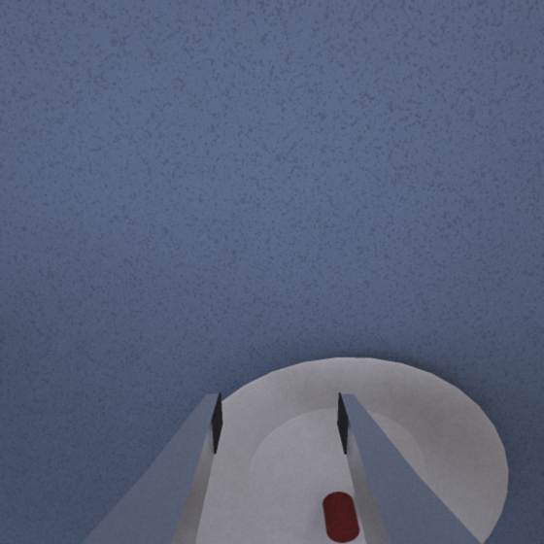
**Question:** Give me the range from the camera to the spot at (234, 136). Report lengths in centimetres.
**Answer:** Approximately 19.9 centimeters

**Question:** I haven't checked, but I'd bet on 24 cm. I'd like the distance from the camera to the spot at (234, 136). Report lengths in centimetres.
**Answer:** Approximately 19.9 centimeters

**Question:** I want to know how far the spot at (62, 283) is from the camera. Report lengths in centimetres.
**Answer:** Approximately 22.7 centimeters

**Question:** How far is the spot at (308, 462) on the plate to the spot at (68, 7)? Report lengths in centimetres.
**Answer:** Approximately 32.4 centimeters

